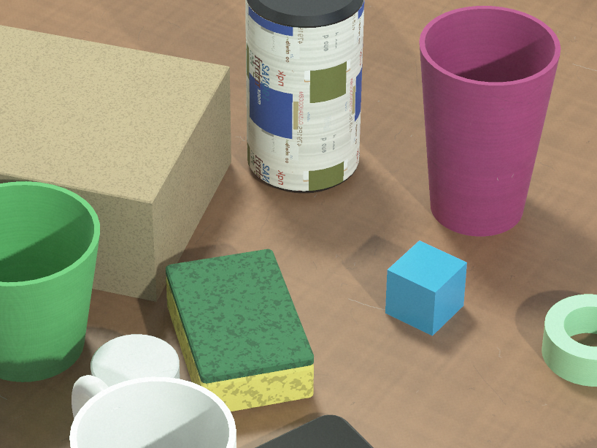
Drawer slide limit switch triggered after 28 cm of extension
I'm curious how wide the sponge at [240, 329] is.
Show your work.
Distance from the camera ≈ 107.7 cm
Edge pixels: (178, 341), (299, 320)
Apparent size = √((299 - 178)² + (341 - 320)²) = 123 px
Focal length ≈ 2070 px
Physical size = distance from the camera · apparent size / focal length = 107.7 · 123 / 2070 = 6.4 cm
